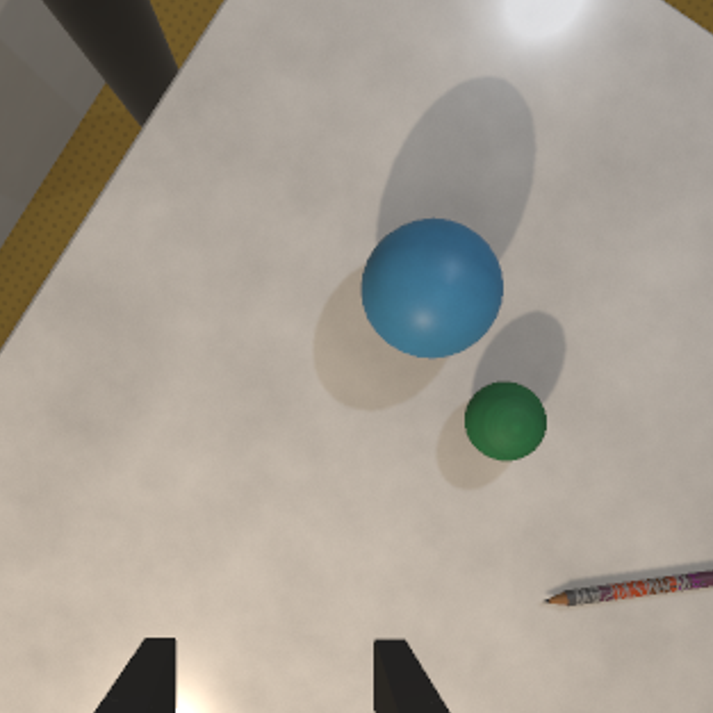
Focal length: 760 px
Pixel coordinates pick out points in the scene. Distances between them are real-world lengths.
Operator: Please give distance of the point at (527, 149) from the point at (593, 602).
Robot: Roughly 24 cm
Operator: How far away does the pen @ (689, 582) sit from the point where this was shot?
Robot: Roughly 42.4 cm
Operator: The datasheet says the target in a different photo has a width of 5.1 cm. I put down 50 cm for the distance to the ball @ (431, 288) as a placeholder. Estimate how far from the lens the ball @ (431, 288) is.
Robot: Roughly 33.9 cm
